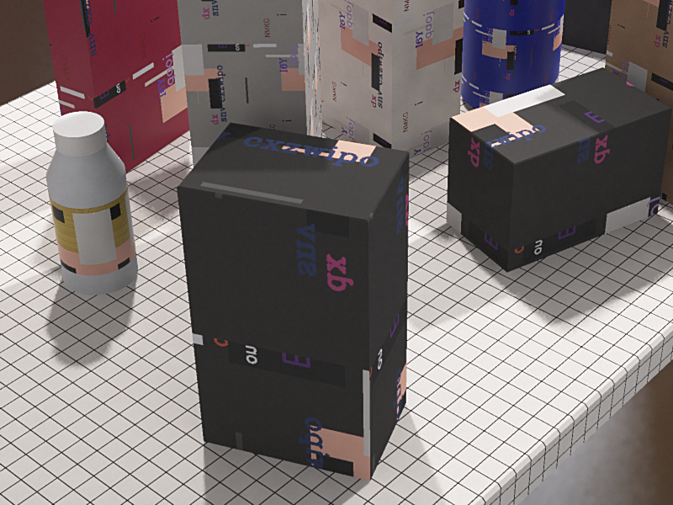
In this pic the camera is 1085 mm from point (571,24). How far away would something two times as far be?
2170 mm
